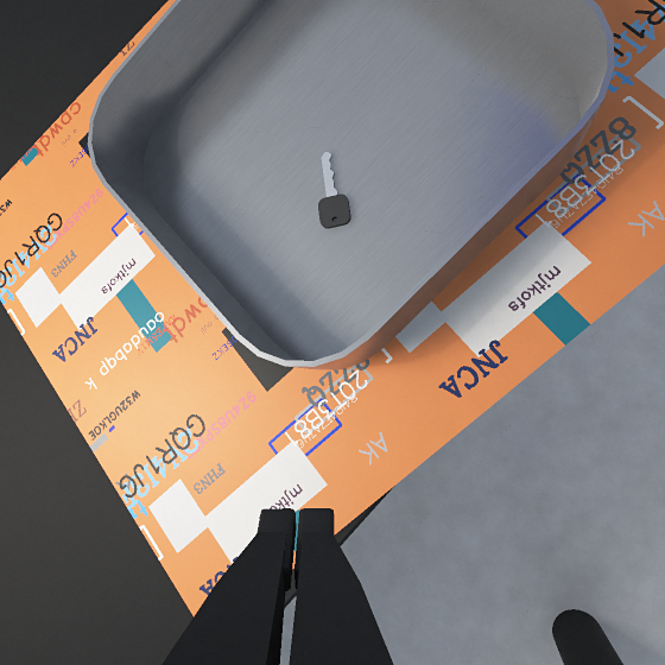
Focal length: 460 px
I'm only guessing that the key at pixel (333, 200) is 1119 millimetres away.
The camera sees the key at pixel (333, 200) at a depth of 308 millimetres.
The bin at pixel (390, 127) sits 307 millimetres from the camera.
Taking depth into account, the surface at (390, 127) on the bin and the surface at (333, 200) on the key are 61 millimetres apart.
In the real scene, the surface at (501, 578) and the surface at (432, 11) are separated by 985 millimetres, point to point.
